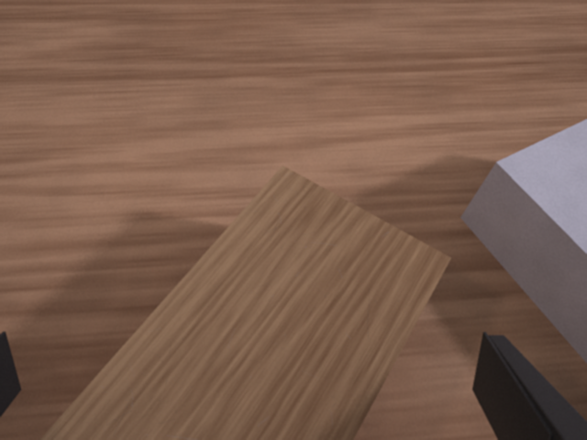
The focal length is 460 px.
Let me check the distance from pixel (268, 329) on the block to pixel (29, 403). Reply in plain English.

The distance is about 8.3 cm.

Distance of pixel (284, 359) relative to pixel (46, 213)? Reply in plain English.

It comes to 11.8 cm.

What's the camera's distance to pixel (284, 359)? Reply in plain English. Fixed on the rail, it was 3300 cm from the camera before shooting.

That 3300 cm doesn't fit this picture. I'd estimate 10.6 cm.

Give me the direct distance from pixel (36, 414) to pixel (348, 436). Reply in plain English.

Roughly 9.6 cm in a straight line.

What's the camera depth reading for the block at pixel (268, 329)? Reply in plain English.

Maybe 11 cm.

